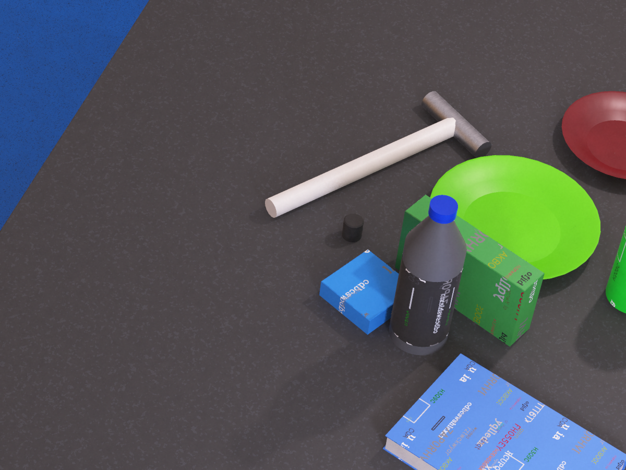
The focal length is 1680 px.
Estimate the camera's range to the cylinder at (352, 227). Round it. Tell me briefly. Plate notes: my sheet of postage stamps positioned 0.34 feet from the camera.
About 7 feet.
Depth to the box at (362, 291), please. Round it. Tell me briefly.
I'd estimate 6 feet.
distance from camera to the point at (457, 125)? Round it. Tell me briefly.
The camera is 7 feet from the point at (457, 125).
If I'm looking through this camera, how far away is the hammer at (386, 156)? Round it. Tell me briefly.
It's roughly 7 feet from the lens.
